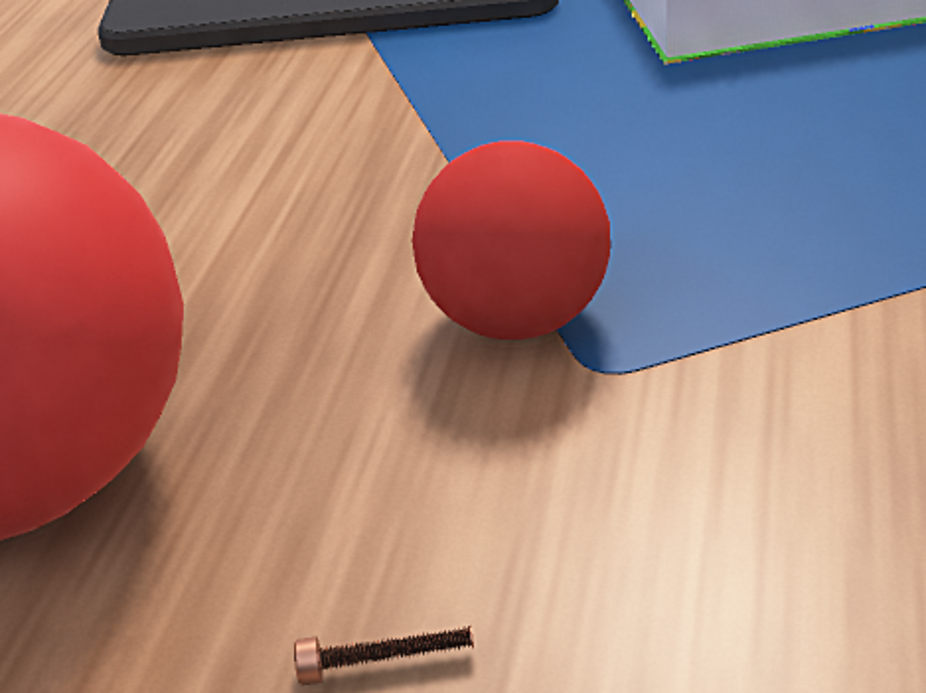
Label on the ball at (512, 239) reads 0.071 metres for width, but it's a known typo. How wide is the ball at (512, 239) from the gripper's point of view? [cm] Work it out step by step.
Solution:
Depth ≈ 29.7 cm
Edges: (413, 239), (609, 239)
Apparent span = 609 - 413 = 196 px
Focal length ≈ 1420 px
Physical span = depth * apparent span / focal length = 29.7 * 196 / 1420 = 4.1 cm
